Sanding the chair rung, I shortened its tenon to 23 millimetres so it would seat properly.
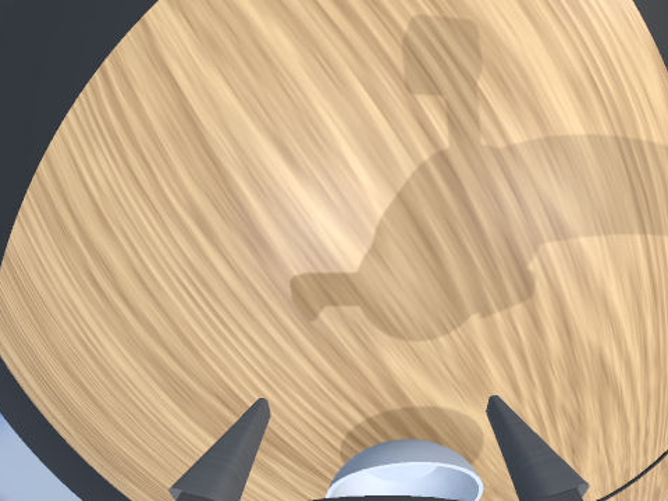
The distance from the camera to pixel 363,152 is 141 millimetres.
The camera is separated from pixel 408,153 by 139 millimetres.
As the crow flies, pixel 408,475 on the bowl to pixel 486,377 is 107 millimetres.
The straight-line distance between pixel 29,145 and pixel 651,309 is 1743 millimetres.
